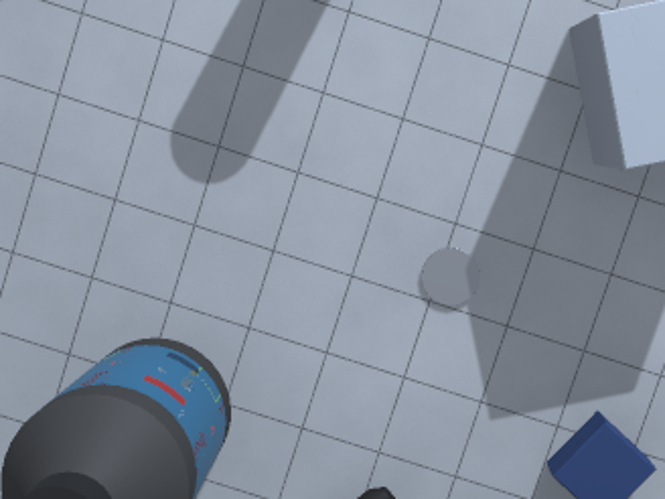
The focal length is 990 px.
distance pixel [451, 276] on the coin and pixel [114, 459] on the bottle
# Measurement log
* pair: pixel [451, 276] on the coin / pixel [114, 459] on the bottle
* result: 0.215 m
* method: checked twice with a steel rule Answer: 0.215 m
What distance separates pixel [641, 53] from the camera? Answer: 0.464 m
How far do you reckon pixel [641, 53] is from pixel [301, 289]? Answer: 0.226 m
